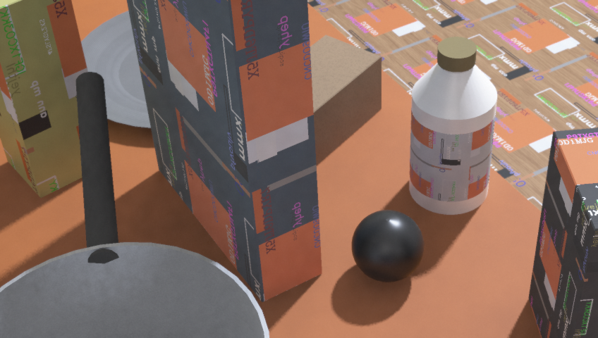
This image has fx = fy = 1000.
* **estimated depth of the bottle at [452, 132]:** 79 cm.
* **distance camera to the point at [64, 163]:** 89 cm.
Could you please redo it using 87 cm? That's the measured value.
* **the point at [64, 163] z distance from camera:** 87 cm.
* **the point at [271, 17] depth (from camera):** 62 cm.
